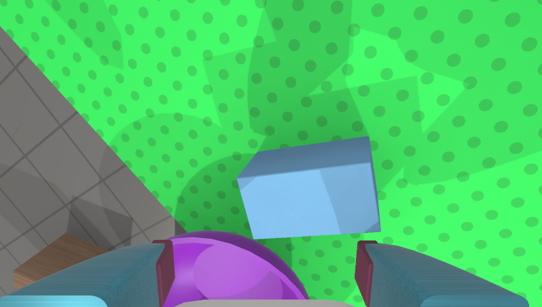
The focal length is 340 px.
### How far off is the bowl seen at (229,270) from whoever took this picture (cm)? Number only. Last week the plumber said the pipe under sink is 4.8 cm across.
19.9

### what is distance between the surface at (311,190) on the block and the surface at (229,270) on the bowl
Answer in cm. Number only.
9.2

